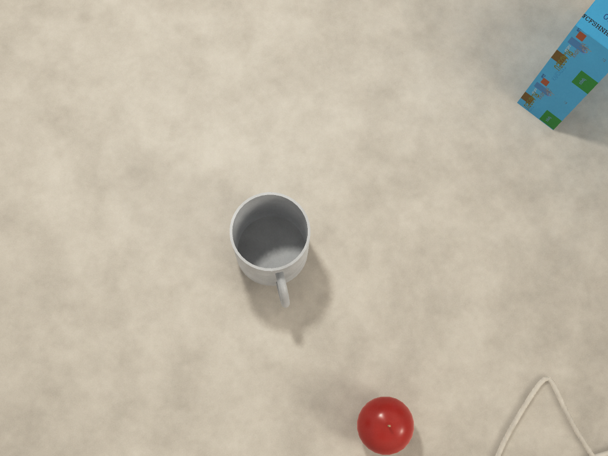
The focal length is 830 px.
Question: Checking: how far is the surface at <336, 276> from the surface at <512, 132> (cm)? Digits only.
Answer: 30.6

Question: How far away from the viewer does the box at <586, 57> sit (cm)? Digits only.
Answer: 91

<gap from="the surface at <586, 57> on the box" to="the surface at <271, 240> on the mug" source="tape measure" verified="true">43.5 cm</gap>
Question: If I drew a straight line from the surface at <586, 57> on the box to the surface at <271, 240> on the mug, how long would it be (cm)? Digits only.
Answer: 43.5

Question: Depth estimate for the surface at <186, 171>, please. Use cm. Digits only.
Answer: 107.3

